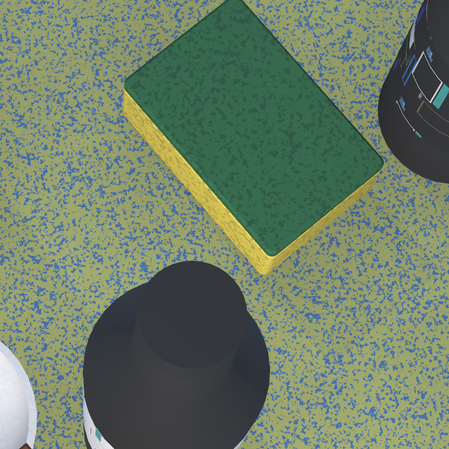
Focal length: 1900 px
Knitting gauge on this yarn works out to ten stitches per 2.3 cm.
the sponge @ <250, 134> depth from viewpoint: 73.1 cm
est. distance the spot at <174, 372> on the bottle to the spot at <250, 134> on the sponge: 22.1 cm
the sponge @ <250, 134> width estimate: 6.6 cm
